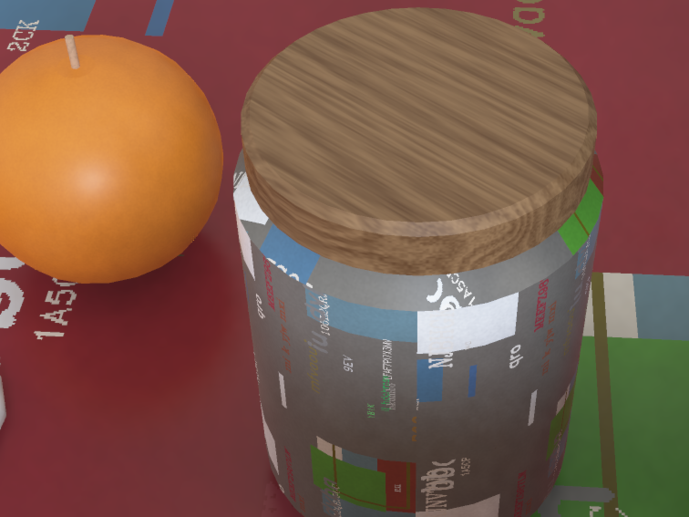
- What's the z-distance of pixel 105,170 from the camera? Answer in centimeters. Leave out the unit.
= 36
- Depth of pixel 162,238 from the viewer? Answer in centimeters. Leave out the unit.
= 38
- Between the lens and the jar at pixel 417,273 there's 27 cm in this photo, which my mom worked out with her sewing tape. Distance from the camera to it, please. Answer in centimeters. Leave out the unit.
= 27
